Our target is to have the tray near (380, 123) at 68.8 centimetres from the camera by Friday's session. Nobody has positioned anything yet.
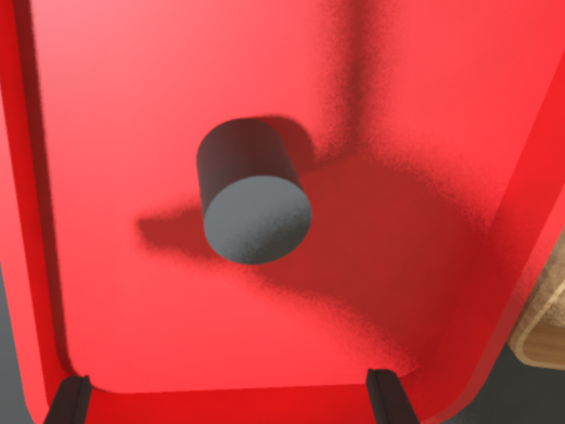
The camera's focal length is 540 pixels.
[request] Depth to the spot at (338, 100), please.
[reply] 16.9 centimetres
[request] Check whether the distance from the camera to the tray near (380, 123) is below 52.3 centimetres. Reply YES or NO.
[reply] YES
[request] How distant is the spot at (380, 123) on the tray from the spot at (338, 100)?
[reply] 1.7 centimetres
